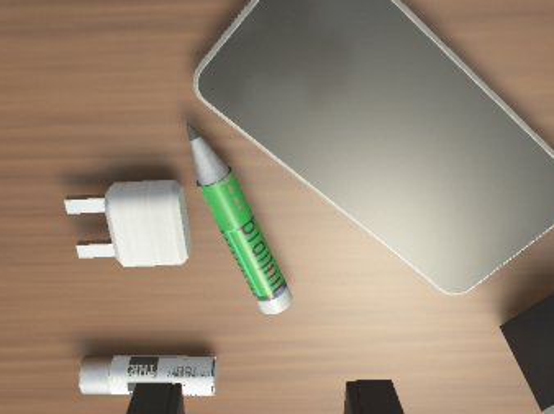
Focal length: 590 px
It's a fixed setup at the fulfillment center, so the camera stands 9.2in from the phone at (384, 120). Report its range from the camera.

The stated value is 9.2in.

